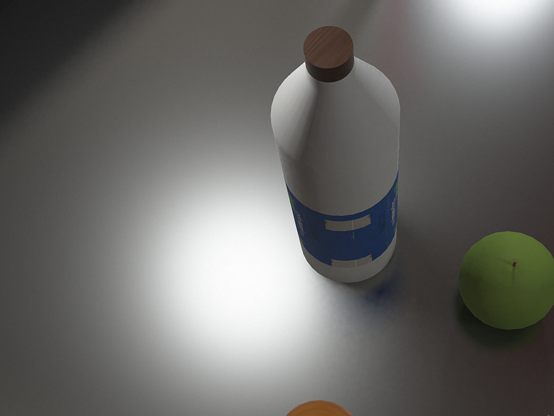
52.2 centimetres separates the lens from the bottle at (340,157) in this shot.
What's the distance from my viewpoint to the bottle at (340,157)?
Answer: 52.2 centimetres.
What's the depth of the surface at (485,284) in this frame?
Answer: 64.3 centimetres.
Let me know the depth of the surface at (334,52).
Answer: 47.7 centimetres.
